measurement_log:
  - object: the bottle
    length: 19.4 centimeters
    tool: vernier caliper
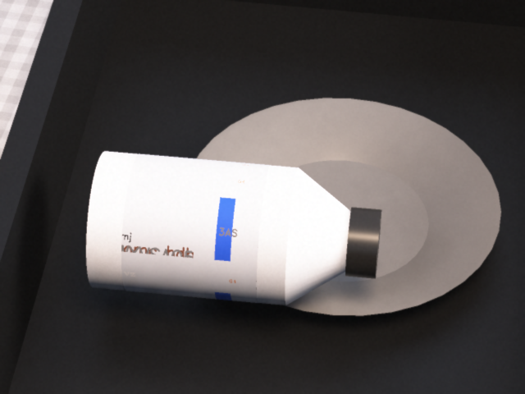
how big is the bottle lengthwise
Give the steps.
Real size = 19.4 cm (your figure)
So the length is 19.4 cm.
